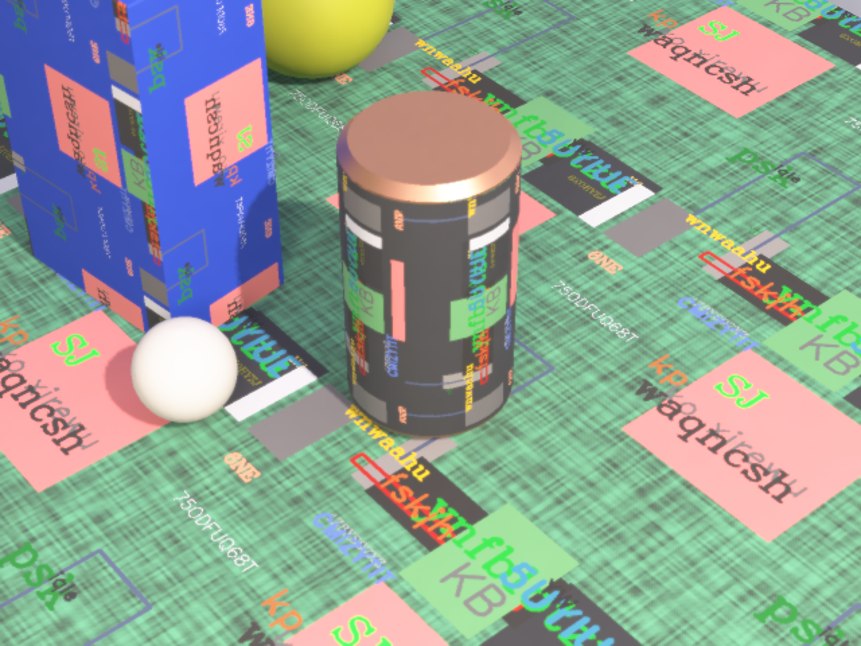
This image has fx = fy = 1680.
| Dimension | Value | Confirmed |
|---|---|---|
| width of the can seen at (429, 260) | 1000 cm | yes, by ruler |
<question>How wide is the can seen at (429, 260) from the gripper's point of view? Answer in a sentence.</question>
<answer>I think there's been a mix-up: it looks like 6.4 cm, not 1000 cm.</answer>
